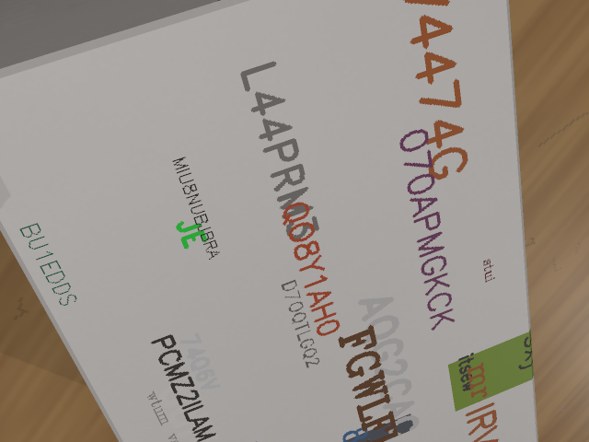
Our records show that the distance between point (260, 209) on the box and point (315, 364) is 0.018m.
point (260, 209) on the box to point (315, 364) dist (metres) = 0.018
